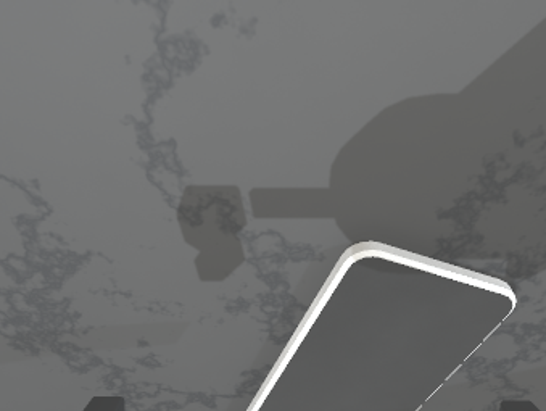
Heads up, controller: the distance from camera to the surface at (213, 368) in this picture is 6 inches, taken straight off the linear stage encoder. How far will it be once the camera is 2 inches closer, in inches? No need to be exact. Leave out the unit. 4
